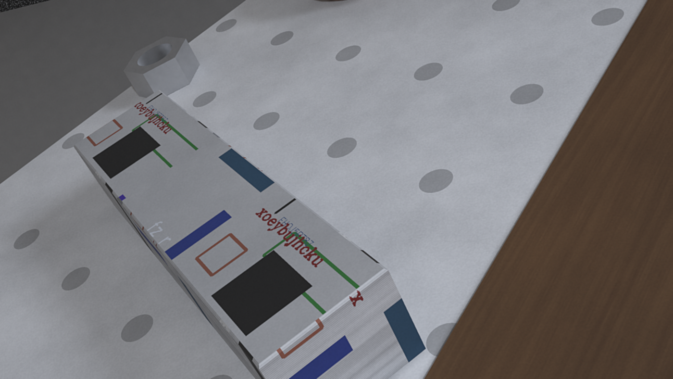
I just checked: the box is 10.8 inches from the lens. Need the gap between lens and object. 10.8 inches
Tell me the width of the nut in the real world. Around 1.4 inches
